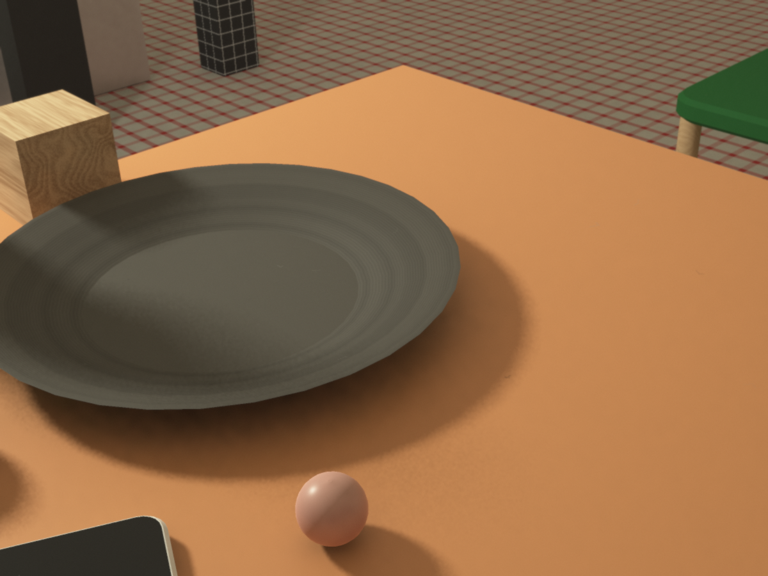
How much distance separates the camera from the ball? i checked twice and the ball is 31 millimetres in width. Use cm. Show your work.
Actual size = 3.1 cm, as given
Edge pixels: (306, 534), (357, 482)
Size in the image = √((357 - 306)² + (534 - 482)²) = 73 px
Focal length ≈ 1020 px
Distance = focal length · actual size / size in the image = 1020 · 3.1 / 73 = 43.3 cm
